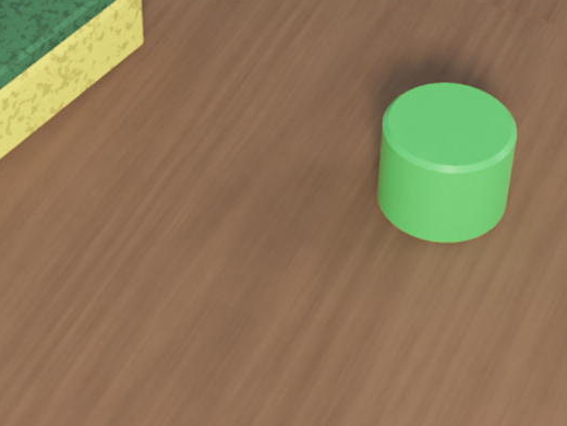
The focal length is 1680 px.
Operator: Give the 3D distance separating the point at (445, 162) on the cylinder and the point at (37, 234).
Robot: ~99 millimetres
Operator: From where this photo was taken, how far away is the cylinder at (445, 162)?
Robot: ~388 millimetres
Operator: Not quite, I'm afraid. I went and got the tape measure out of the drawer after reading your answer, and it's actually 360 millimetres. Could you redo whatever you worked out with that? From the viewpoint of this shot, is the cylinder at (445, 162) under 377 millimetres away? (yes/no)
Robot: yes
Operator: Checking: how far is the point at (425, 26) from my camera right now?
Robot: ~430 millimetres
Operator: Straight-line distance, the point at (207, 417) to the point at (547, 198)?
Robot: ~100 millimetres
